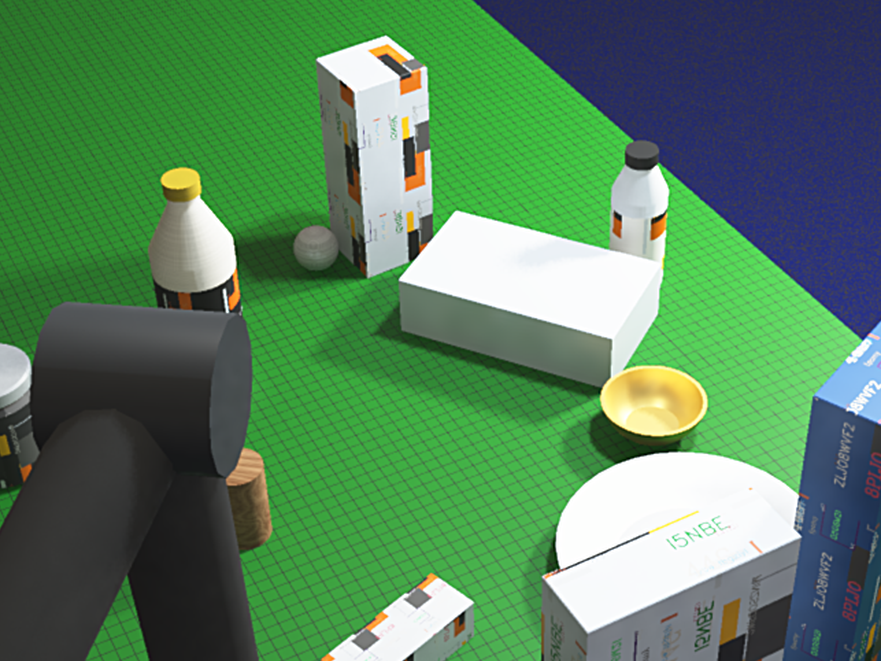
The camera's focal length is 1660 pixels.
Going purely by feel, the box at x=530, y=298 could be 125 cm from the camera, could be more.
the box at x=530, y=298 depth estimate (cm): 146
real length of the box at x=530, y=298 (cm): 22
